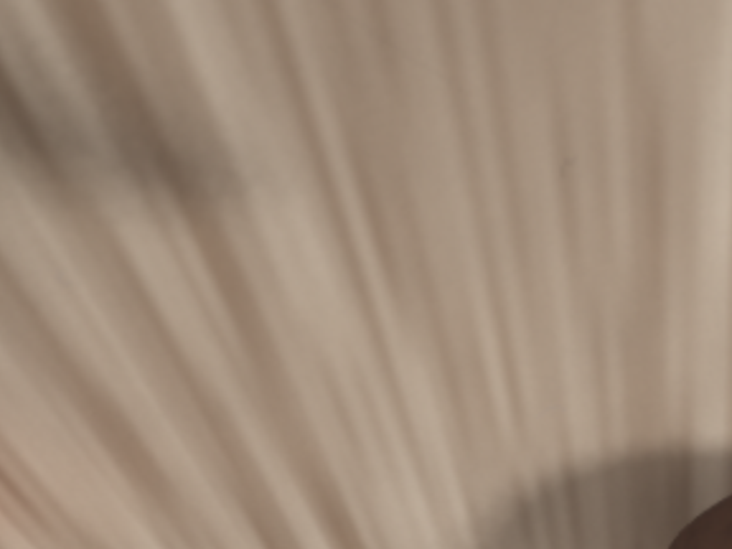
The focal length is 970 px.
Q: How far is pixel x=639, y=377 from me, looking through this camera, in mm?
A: 133 mm from the camera.
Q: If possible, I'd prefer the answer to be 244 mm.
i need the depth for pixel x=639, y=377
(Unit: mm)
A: Estimated at 133 mm.
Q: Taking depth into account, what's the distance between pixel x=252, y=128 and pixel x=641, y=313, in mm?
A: About 56 mm.
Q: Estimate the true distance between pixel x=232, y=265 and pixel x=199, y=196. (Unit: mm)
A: 11 mm or so.
